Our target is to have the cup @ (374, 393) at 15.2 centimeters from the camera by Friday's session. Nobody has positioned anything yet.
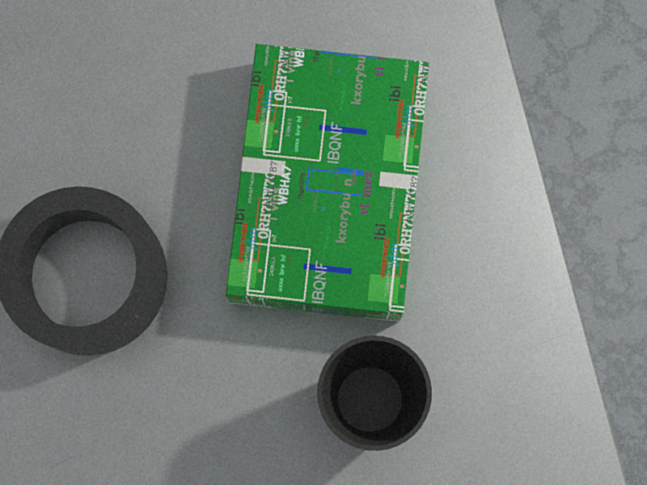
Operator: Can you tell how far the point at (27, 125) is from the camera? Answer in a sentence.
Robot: It's about 106.4 centimeters away.
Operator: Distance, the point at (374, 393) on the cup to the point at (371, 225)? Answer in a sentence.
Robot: My estimate is 11.5 centimeters.
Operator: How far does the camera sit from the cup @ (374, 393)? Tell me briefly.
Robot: Around 103.4 centimeters.
